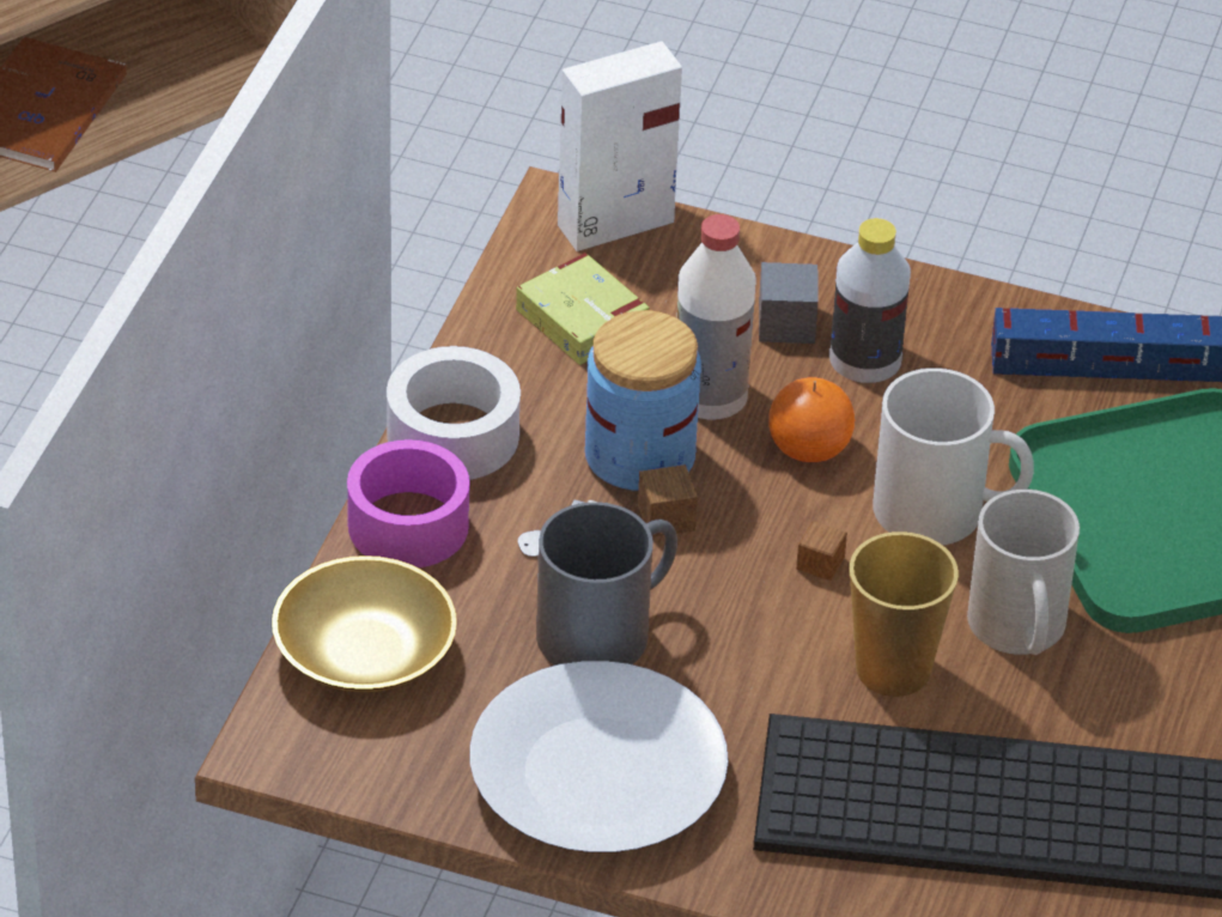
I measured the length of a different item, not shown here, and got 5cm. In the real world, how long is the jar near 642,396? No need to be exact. 13cm
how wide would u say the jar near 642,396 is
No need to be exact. 9cm
